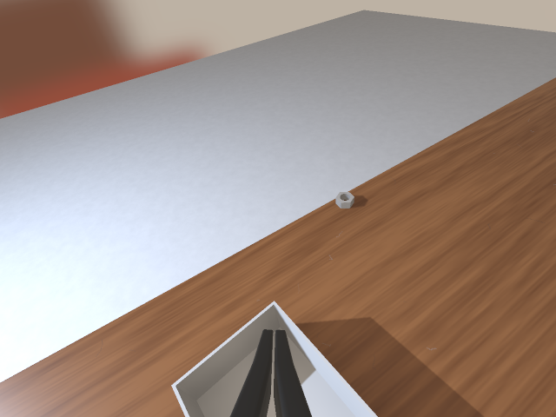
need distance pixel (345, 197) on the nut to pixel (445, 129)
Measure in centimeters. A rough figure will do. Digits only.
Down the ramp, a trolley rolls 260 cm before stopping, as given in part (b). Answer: 212
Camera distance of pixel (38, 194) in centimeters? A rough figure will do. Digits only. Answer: 209
